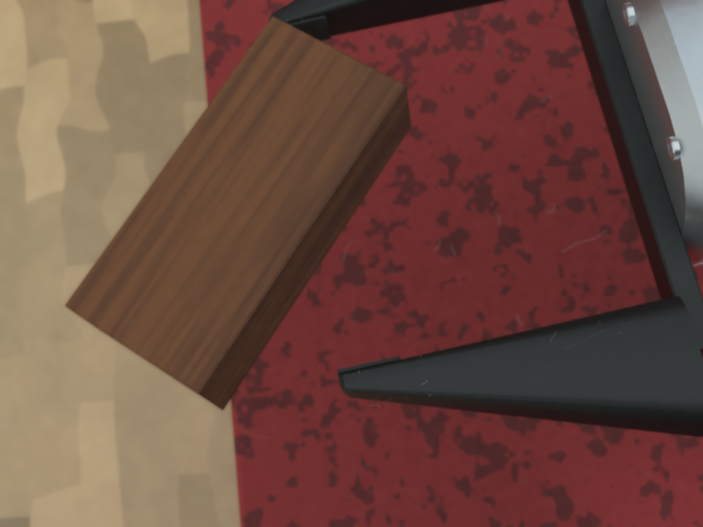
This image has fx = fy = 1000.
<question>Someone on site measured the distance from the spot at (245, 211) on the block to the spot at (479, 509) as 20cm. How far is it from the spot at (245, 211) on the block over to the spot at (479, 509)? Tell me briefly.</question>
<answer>From what you told me, 20cm.</answer>
